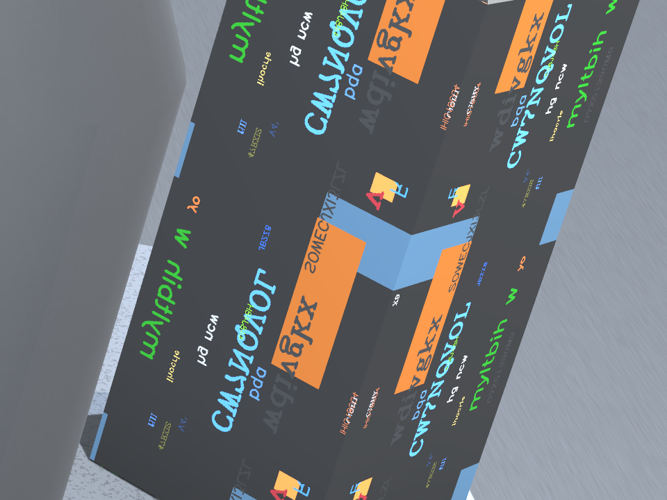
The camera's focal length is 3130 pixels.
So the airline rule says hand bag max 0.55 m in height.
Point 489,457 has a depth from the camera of 3.074 m.
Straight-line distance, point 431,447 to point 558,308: 2.644 m.
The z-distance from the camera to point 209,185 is 0.849 m.
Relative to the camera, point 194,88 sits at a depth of 3.866 m.
